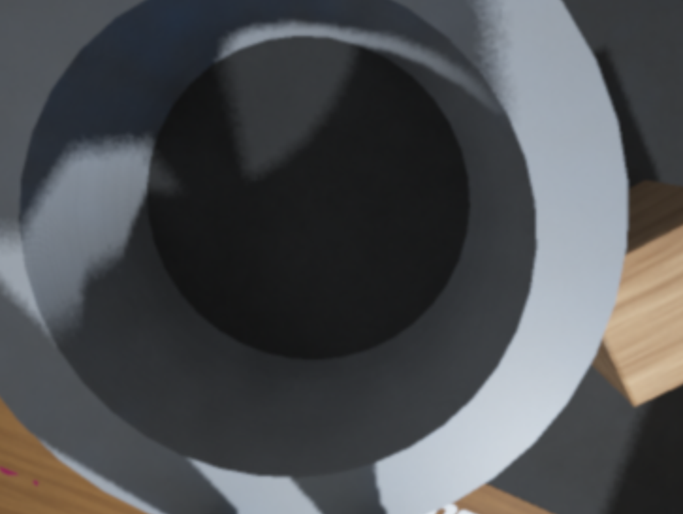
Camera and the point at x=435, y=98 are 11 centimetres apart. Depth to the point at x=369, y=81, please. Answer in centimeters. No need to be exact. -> 11
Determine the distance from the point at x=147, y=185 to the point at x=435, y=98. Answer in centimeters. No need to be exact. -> 6
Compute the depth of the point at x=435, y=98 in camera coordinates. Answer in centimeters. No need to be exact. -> 11
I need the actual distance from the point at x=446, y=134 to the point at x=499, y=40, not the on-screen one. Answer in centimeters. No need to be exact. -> 5
